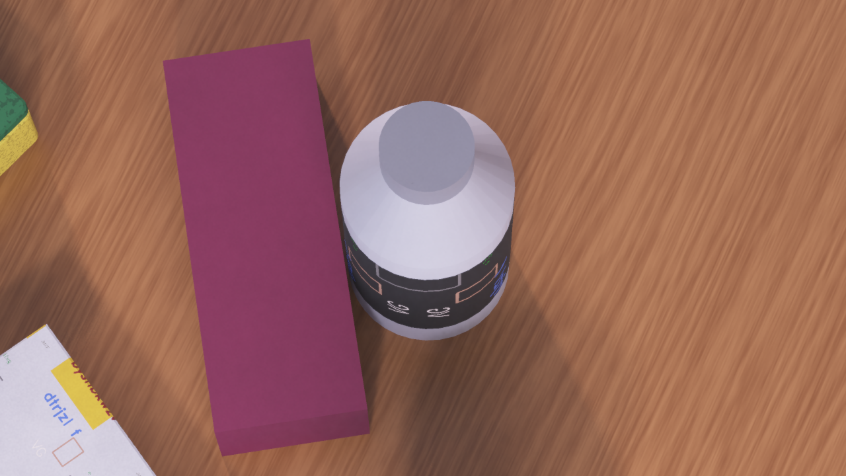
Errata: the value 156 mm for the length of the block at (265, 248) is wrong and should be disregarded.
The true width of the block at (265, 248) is 51 mm.
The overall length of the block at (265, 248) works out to 139 mm.
